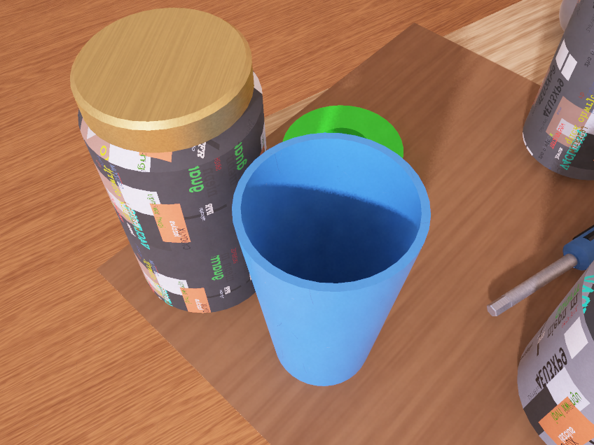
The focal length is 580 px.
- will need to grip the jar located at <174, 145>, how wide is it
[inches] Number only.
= 2.5
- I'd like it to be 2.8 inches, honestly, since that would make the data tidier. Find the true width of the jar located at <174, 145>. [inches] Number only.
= 2.5
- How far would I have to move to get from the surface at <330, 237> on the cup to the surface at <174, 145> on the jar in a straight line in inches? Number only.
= 3.6
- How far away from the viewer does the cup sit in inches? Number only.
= 10.2
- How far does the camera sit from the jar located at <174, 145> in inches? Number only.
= 7.8
